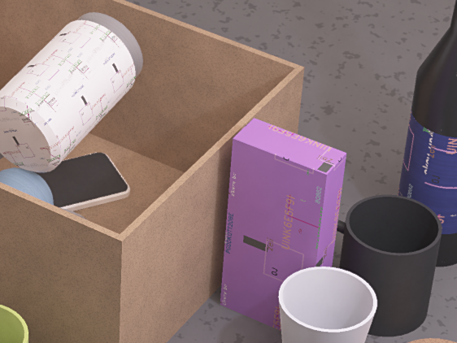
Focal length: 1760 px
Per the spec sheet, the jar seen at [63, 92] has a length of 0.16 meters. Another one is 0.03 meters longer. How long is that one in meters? 0.19 meters
